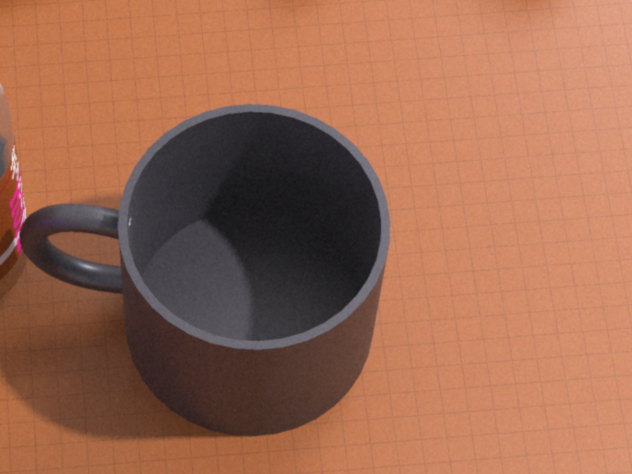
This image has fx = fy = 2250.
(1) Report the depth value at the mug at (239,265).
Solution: That's 32.6 inches.
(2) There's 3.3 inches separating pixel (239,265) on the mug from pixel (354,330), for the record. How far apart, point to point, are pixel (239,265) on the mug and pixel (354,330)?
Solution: According to the information above, 3.3 inches.
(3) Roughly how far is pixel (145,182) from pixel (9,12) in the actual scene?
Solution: Straight line: 5.5 inches.
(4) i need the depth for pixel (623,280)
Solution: 32.6 inches.
